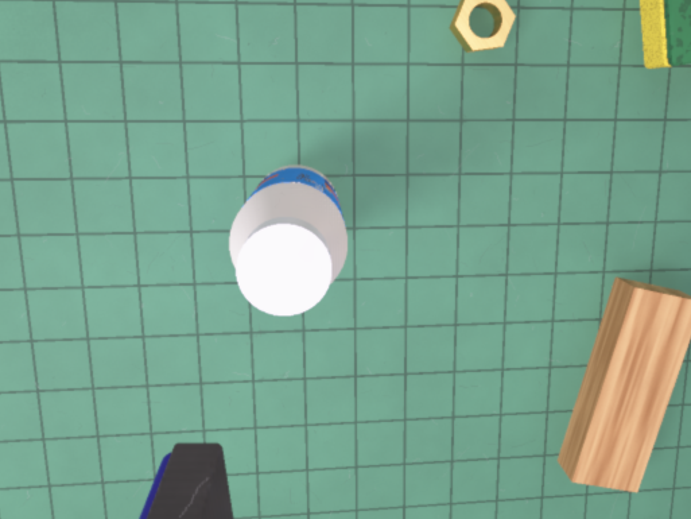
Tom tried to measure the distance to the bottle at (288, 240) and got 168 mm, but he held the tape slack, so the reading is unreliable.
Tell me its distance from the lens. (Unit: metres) 0.187 metres
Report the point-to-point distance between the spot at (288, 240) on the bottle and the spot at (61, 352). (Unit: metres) 0.192 metres
